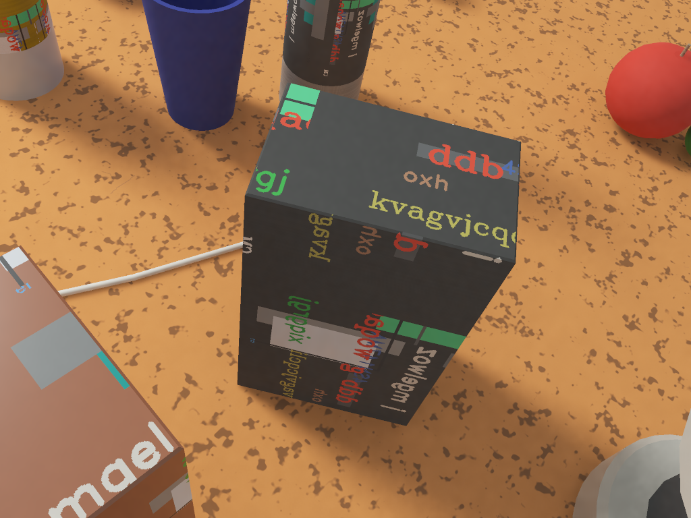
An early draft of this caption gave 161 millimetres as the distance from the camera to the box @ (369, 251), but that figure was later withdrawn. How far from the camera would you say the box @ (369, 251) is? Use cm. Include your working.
Real span ≈ 9.6 cm
Opposite edges: (244, 228), (495, 292)
Apparent span = sqrt((495 - 244)^2 + (292 - 228)^2) = 259 px
Focal length ≈ 640 px
Depth = focal length * real span / apparent span = 640 * 9.6 / 259 = 23.7 cm
